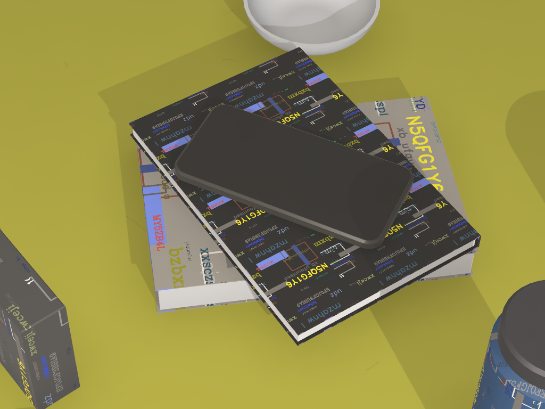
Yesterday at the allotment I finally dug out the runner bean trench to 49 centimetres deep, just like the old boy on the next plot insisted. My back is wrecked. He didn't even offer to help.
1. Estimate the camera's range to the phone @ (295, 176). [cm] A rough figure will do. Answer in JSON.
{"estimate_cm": 86}
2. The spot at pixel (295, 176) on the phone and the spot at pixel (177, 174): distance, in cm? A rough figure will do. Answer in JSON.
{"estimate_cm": 8}
